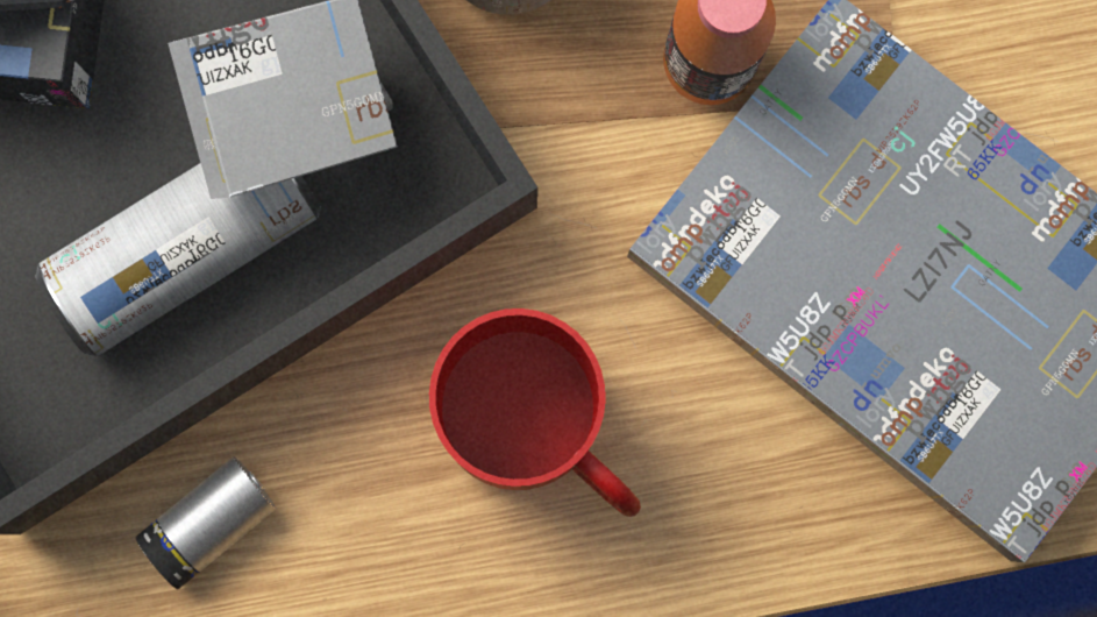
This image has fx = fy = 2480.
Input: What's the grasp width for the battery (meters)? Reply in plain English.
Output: My estimate is 0.032 m.
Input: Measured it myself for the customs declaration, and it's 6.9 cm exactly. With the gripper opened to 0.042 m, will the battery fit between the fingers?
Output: no
